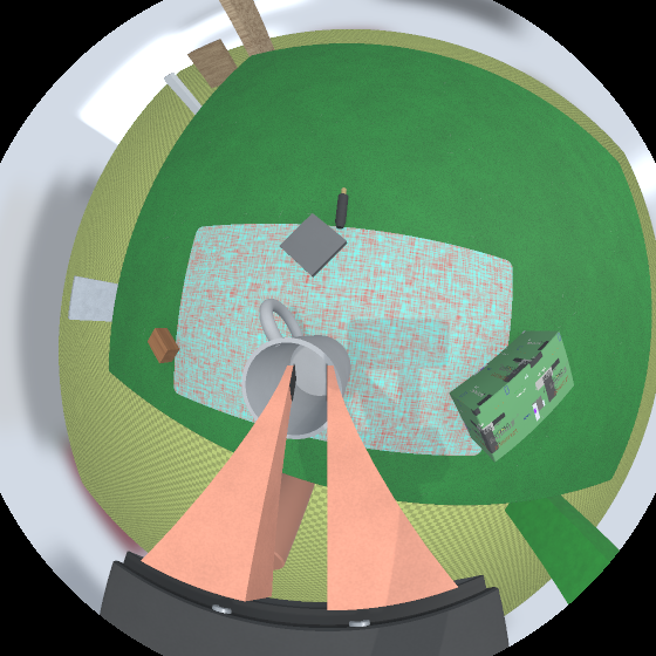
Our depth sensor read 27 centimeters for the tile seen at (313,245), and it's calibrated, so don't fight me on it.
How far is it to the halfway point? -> That would be 13.5 centimeters.
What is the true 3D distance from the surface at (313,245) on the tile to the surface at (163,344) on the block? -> 26.2 centimeters
